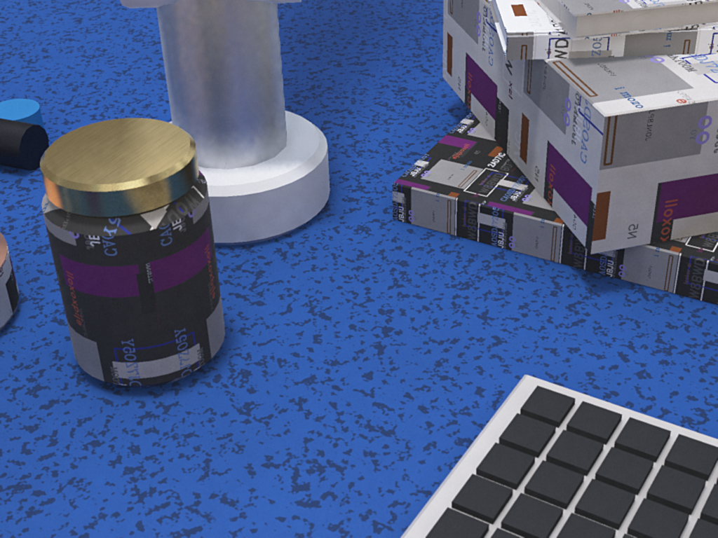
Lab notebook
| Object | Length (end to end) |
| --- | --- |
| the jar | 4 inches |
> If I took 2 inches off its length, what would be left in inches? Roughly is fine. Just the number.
2
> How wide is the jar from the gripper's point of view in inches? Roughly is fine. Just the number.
2
